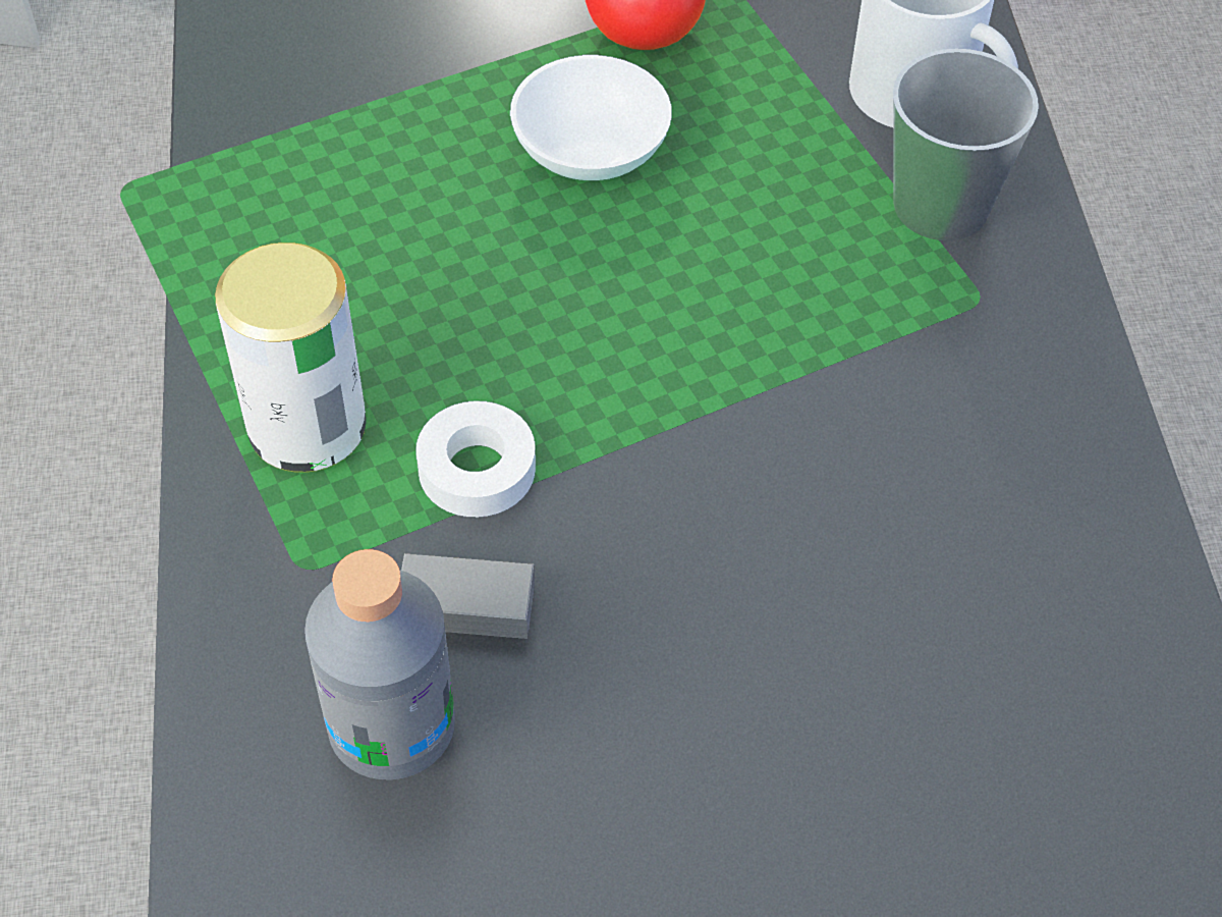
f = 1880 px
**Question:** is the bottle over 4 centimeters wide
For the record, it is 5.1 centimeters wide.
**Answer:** yep

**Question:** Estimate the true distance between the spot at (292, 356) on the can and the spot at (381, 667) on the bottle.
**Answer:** 15.4 centimeters

